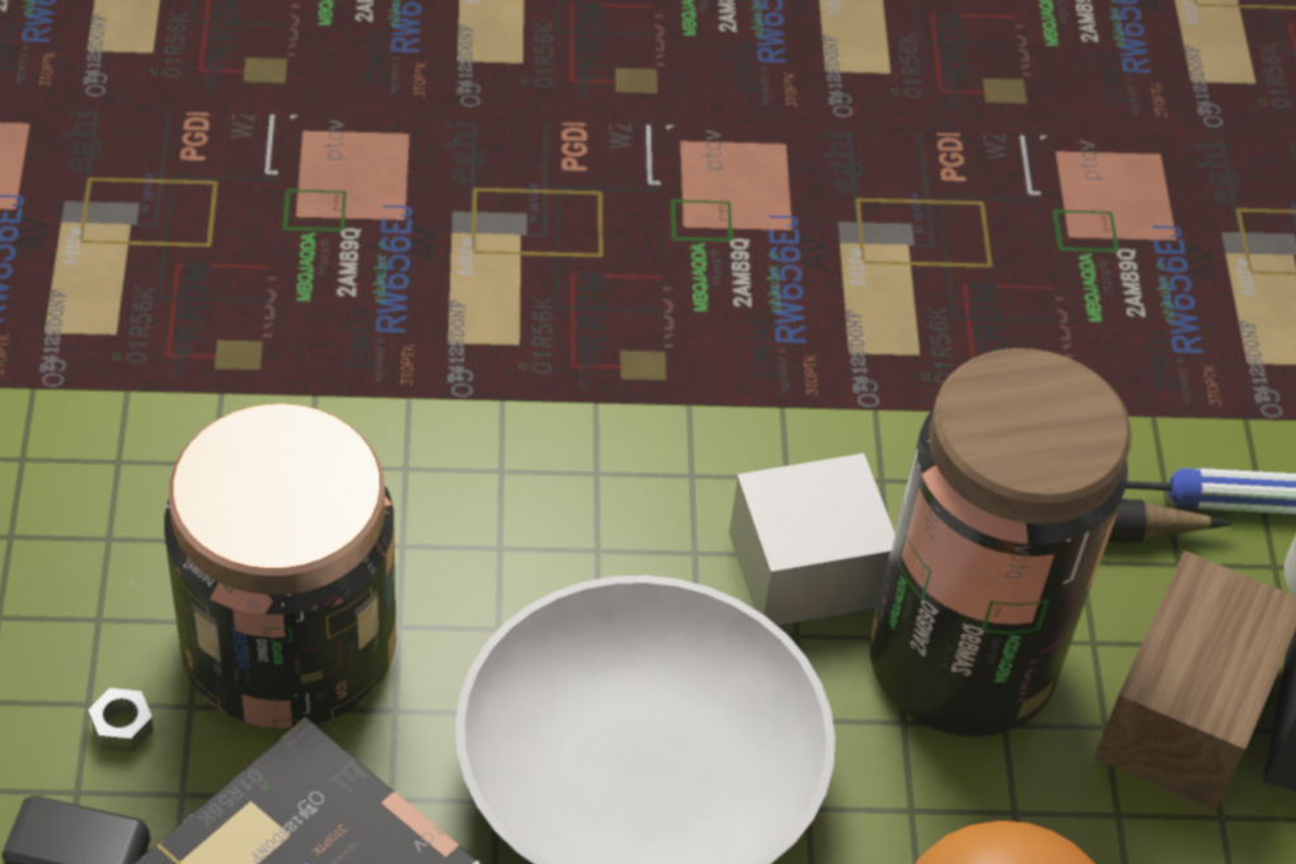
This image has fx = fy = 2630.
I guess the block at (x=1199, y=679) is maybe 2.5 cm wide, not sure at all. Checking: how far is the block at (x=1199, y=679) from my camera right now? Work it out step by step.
Real size ≈ 4.5 cm
Endpoints: (1138, 652), (1262, 706)
Size in pixels = √((1262 − 1138)² + (706 − 652)²) = 135 px
Depth = focal length × real size / size in pixels = 2630 × 4.5 / 135 = 87.7 cm
